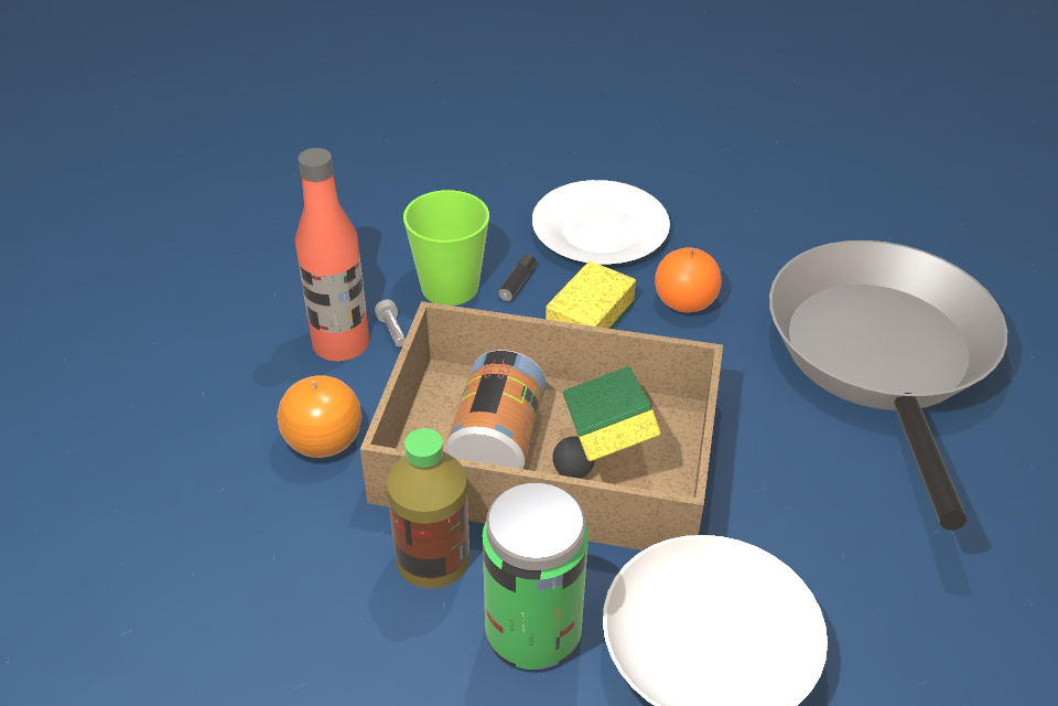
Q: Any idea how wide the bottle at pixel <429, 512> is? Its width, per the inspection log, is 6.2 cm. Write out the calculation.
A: Real size: about 6.2 cm (from the question)
So the width is 6.2 cm.
